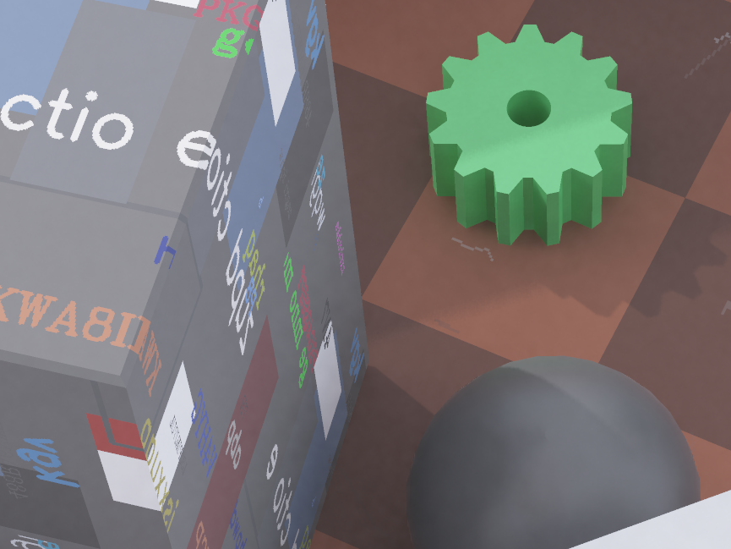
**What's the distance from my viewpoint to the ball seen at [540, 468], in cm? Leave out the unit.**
35.1

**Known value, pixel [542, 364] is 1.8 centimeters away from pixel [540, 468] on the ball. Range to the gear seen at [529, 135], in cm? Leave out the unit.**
40.1

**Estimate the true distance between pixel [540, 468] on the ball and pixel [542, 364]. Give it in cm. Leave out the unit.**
1.8

